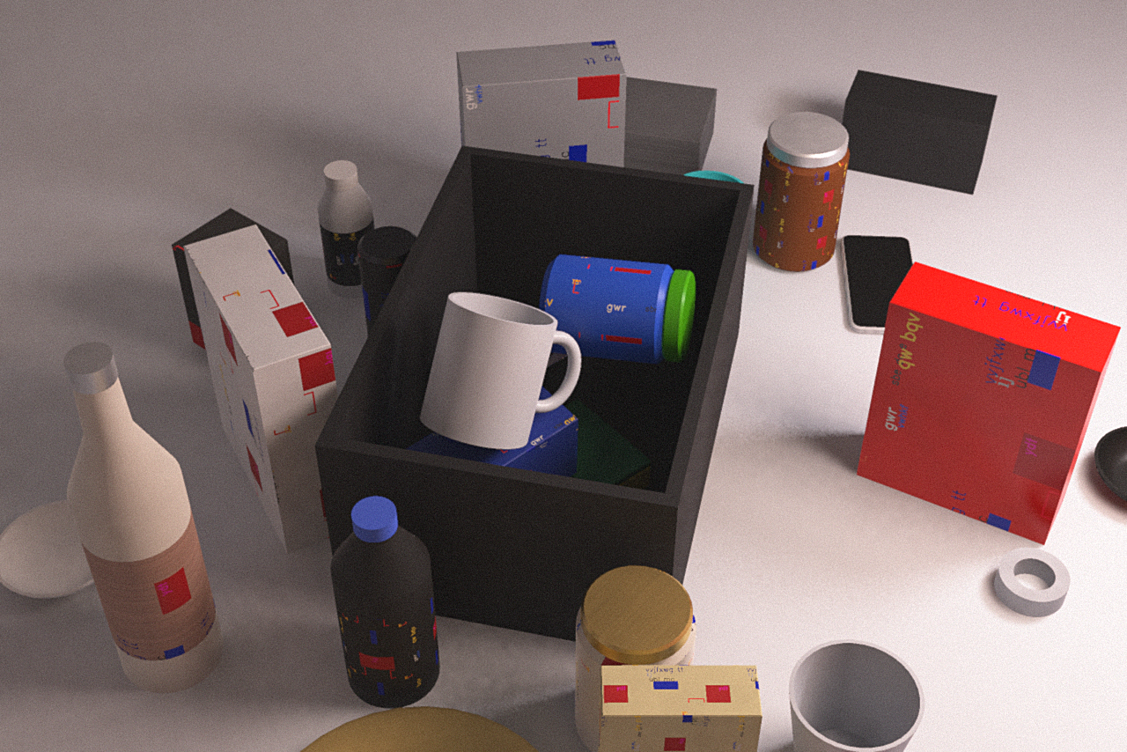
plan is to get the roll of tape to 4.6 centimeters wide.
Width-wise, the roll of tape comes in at 5.3 centimeters.
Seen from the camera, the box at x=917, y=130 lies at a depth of 154.7 centimeters.
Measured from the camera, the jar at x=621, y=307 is 116.1 centimeters away.
